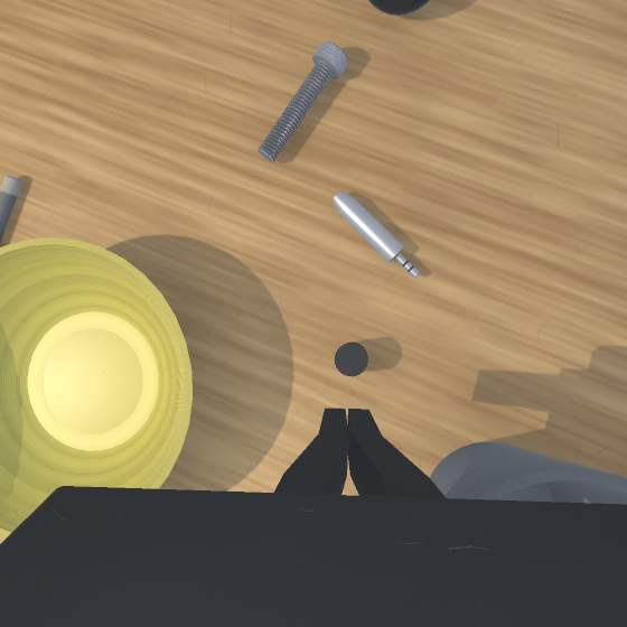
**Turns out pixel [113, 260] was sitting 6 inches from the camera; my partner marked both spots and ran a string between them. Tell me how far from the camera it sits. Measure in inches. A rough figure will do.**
6 inches

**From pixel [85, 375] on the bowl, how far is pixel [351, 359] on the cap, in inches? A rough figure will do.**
4 inches

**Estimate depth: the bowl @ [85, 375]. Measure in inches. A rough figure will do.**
7 inches

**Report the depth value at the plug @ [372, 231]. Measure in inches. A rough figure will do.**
7 inches

